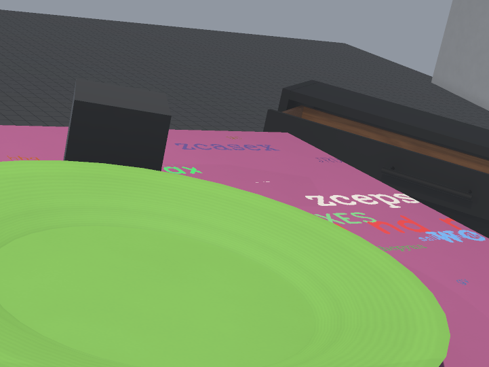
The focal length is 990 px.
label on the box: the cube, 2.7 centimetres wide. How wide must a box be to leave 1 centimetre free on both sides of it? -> 4.7 centimetres
